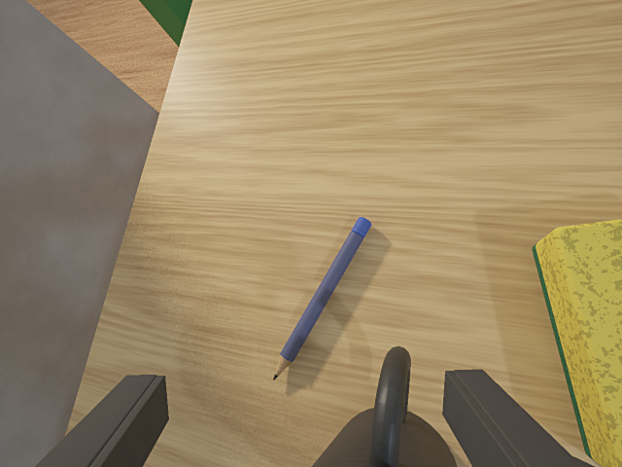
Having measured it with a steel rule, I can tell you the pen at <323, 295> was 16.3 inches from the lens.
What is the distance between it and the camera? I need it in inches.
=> The camera is 16.3 inches from the pen at <323, 295>.
